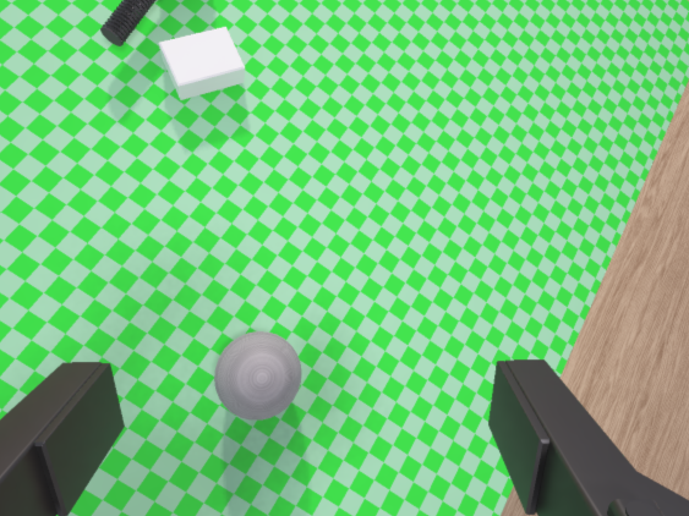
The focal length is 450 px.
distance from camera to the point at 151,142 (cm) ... 39.3
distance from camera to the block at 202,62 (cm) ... 39
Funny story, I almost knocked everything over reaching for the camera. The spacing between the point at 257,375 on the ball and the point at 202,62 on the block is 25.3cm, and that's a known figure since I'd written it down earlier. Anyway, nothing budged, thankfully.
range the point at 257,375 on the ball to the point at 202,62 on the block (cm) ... 25.3
